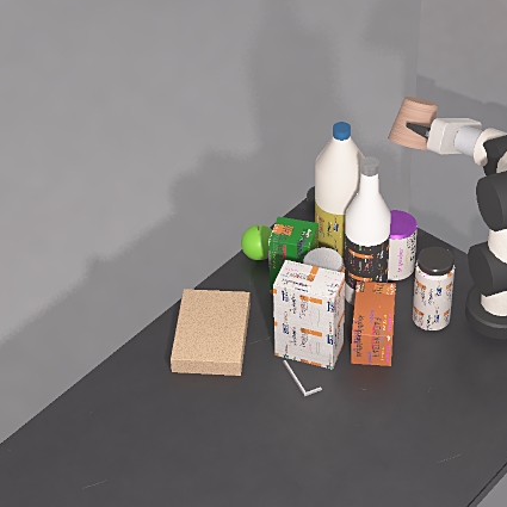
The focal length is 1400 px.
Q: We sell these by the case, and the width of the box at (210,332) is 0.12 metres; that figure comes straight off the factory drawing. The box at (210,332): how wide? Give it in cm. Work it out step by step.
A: True span = 12.0 cm (from the question)
Answer: 12.0 cm
